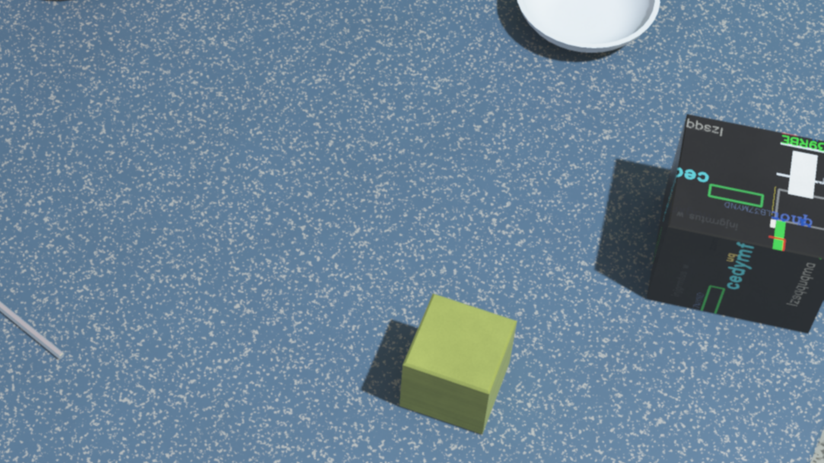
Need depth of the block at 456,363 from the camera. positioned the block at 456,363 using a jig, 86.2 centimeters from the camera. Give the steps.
Distance from the camera = 86.2 cm, as given
So the depth is 86.2 cm.
